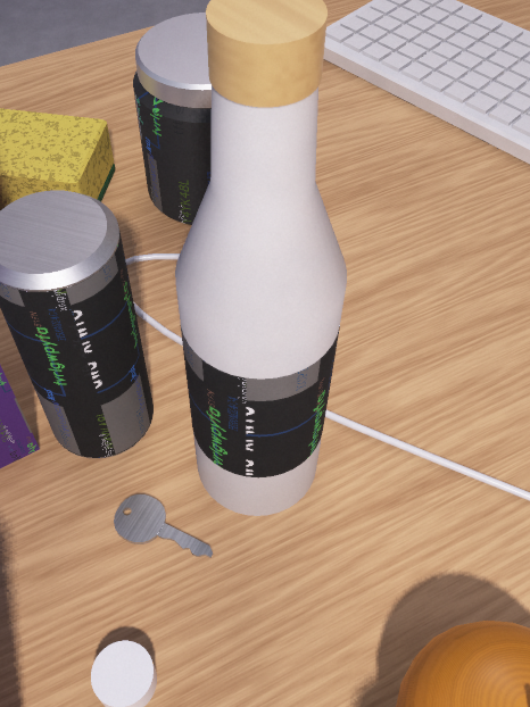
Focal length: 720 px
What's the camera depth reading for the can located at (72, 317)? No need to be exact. 11 in
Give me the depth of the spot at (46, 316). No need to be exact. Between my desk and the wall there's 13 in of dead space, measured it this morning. 11 in
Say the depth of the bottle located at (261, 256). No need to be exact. 9 in
